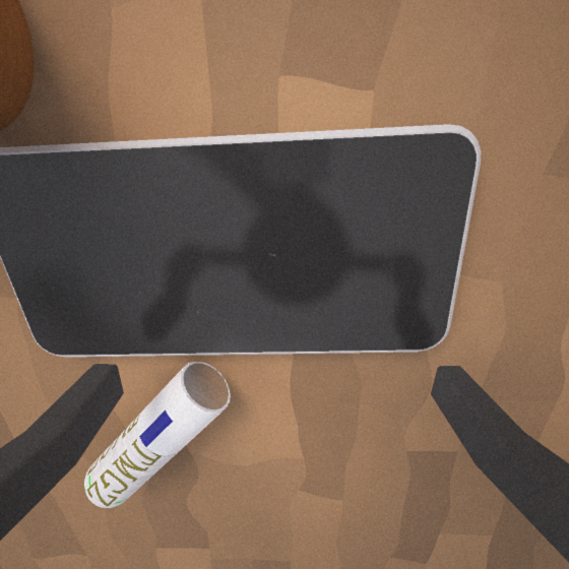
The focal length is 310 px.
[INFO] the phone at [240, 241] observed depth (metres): 0.09
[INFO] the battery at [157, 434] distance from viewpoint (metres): 0.11
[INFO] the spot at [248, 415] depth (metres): 0.13
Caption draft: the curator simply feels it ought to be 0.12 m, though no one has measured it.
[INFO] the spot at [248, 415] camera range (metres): 0.13
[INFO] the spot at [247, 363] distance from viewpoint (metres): 0.12
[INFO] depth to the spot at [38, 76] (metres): 0.08
